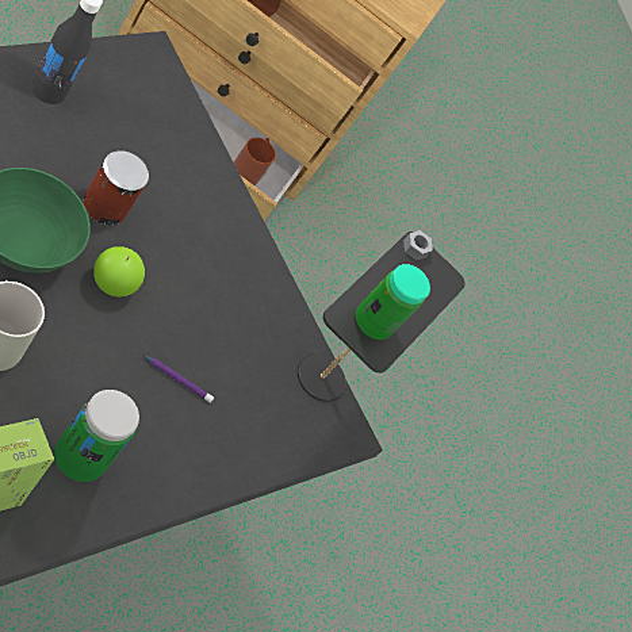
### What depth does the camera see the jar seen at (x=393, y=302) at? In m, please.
~1.99 meters

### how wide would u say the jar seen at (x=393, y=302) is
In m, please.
~0.06 meters

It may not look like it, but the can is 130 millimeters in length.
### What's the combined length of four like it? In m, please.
0.52 meters

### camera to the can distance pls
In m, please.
~2.26 meters

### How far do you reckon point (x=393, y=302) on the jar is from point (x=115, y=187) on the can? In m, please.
~0.52 meters

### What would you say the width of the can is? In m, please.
~0.08 meters

